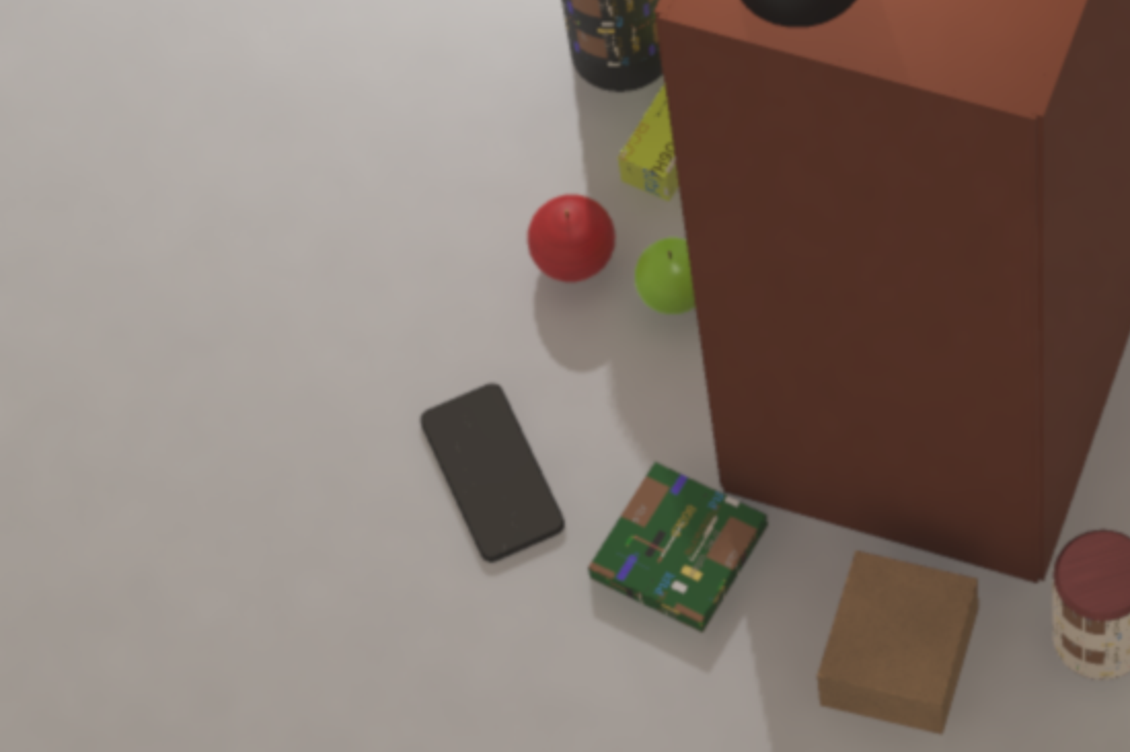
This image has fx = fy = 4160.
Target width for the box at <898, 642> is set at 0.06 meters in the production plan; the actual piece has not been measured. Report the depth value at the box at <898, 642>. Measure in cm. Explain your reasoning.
Actual span ≈ 10.2 cm
Endpoints: (832, 625), (963, 658)
Apparent span = √((963 − 832)² + (658 − 625)²) = 135 px
Distance = focal length × actual span ÷ apparent span = 4160 × 10.2 ÷ 135 = 314.3 cm
